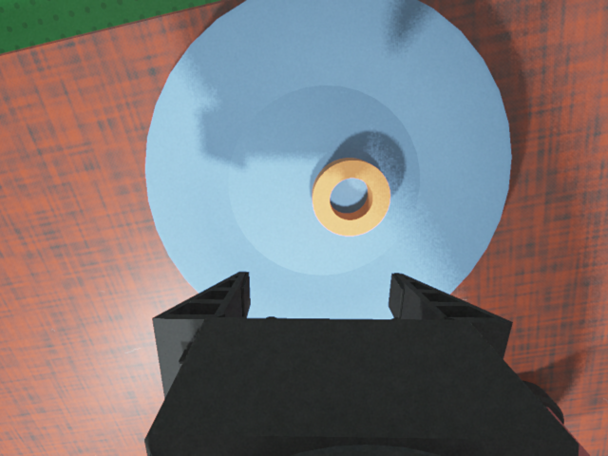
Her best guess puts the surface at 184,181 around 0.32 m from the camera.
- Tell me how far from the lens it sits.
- 0.231 m
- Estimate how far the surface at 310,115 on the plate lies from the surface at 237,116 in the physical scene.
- 0.053 m
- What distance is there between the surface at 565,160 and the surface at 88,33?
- 0.366 m
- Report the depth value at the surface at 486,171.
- 0.225 m
